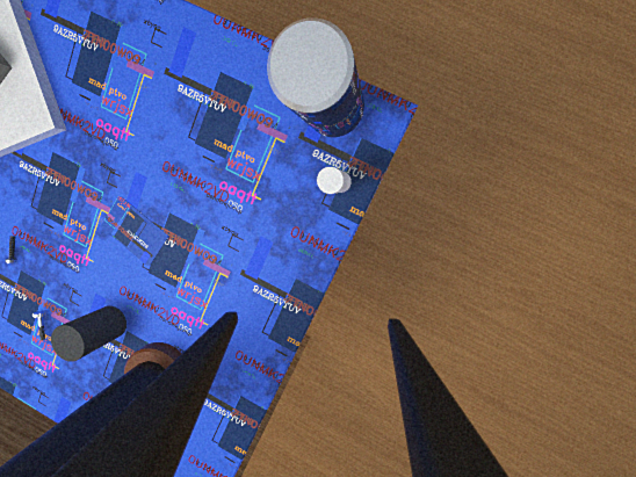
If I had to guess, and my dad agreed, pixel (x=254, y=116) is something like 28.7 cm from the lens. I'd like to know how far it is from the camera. 35.4 cm
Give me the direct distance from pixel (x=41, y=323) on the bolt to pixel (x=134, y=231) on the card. 20.7 cm
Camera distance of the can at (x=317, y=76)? 21.5 cm
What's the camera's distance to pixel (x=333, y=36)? 20.8 cm
